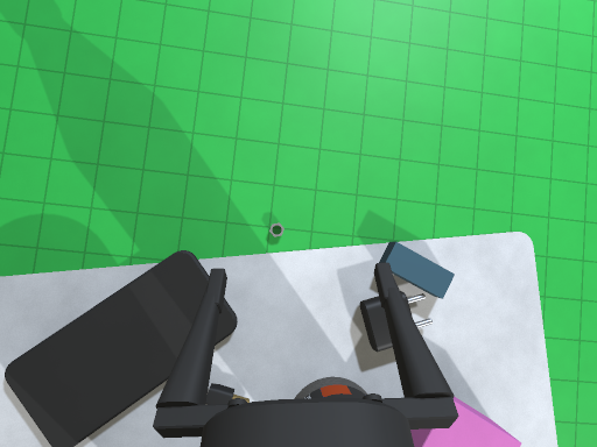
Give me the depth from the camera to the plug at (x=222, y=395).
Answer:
Roughly 0.238 m.
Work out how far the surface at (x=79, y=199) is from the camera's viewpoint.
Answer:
The camera is 0.249 m from the surface at (x=79, y=199).
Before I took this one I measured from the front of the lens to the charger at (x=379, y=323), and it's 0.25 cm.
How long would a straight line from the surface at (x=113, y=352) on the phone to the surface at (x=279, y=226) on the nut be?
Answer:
Straight line: 0.143 m.
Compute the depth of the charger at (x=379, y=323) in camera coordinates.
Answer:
It looks closer to 0.247 m, so I'd double-check that 0.25 cm.
